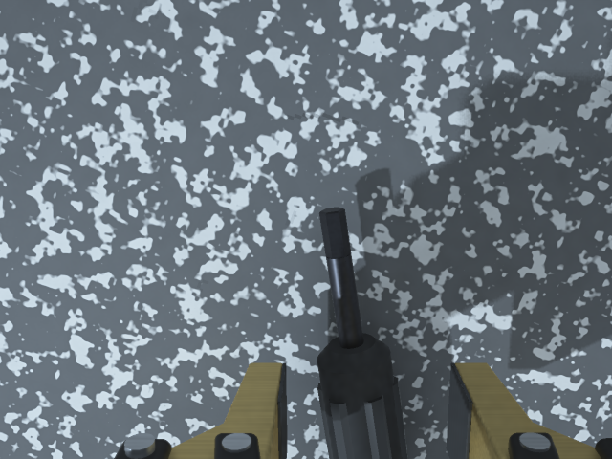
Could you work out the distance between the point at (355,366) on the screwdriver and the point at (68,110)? 3.3 inches.
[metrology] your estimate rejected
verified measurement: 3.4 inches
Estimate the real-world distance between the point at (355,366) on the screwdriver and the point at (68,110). 3.4 inches.
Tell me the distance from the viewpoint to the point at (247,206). 5.5 inches.
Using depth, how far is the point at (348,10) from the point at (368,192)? 1.6 inches.
